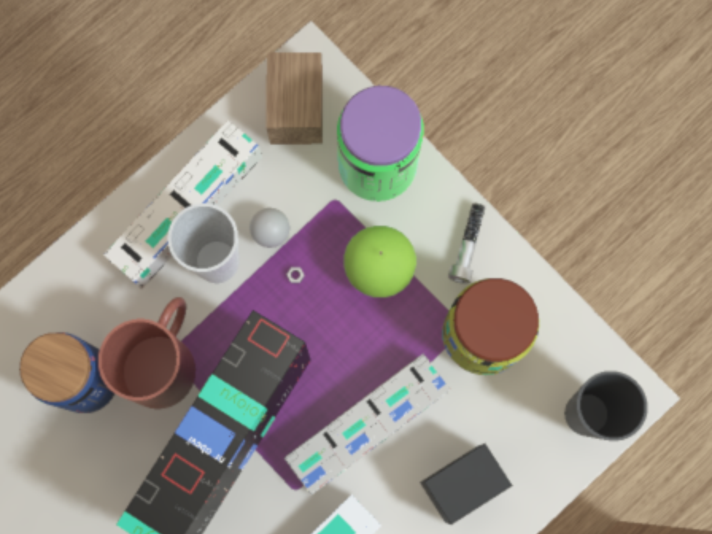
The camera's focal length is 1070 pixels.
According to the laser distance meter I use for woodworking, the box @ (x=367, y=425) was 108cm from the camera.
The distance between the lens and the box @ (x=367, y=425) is 108cm.
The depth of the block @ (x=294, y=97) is 113cm.
